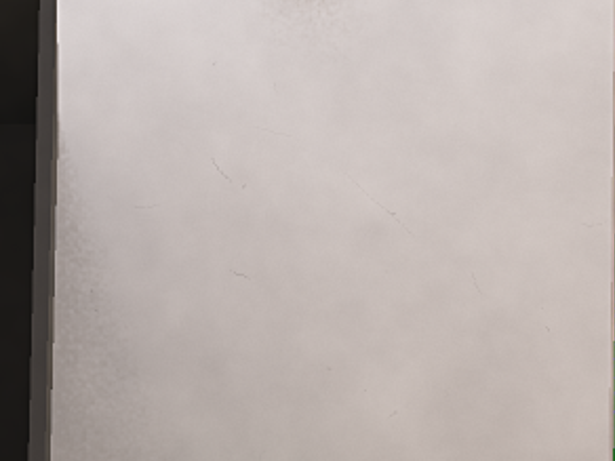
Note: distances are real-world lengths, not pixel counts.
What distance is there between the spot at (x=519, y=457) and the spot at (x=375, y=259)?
about 12cm

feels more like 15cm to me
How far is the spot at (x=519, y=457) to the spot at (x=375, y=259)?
about 12cm

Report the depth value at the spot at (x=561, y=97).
about 282cm

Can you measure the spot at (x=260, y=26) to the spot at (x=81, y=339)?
about 19cm

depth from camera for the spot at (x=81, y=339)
about 277cm

